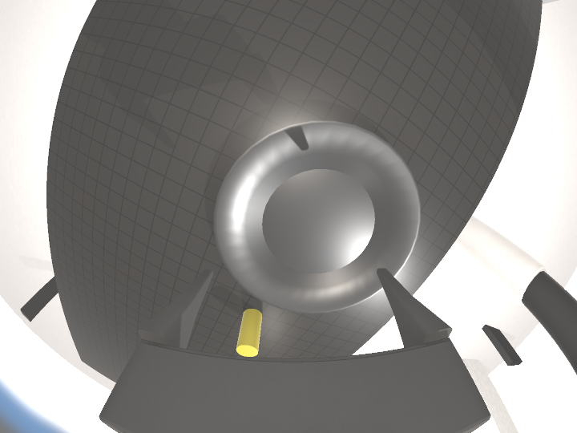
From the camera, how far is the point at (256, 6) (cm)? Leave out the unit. 13
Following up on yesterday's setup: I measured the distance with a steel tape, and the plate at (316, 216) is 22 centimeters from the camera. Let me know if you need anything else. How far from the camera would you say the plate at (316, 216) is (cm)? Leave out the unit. 22
